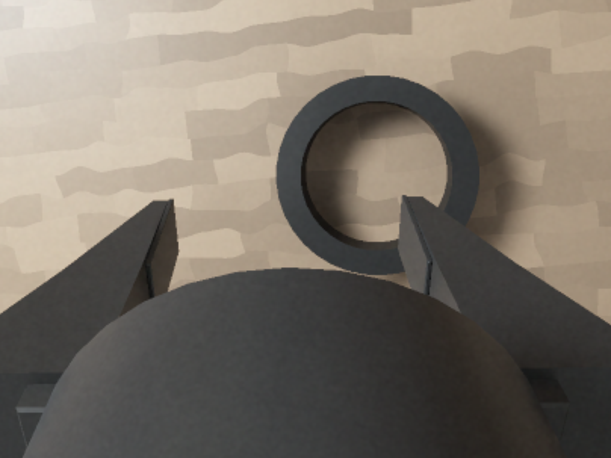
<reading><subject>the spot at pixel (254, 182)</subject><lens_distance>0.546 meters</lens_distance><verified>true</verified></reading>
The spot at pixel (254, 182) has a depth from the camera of 0.546 meters.
